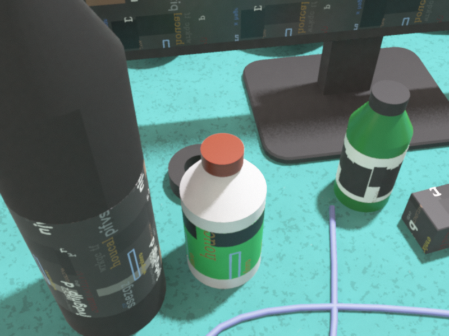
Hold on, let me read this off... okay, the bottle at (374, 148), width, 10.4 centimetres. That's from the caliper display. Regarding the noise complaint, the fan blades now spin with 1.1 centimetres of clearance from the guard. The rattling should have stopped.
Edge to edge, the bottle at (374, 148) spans 10.4 centimetres.
